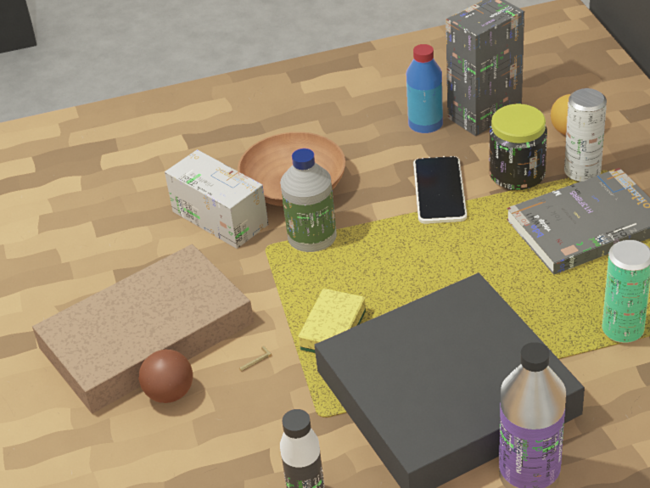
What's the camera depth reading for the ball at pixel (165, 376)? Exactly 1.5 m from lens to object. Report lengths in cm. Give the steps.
Depth ≈ 150.0 cm (from the question)
So the depth is 150.0 cm.
